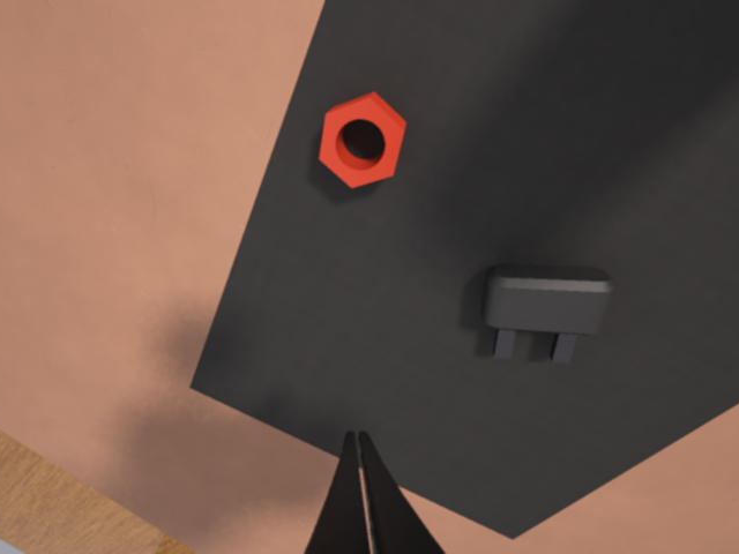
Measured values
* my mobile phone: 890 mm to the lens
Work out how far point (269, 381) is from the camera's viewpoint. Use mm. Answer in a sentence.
It's 217 mm away.
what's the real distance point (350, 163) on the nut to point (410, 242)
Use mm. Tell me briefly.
Approximately 42 mm.
